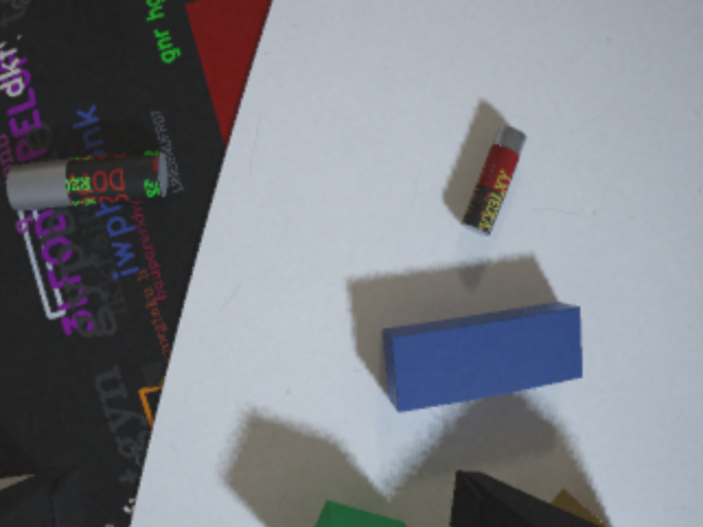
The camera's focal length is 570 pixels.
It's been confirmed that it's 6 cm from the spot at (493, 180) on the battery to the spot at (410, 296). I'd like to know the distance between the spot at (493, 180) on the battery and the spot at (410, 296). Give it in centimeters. 6 cm
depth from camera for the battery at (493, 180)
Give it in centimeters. roughly 23.1 cm
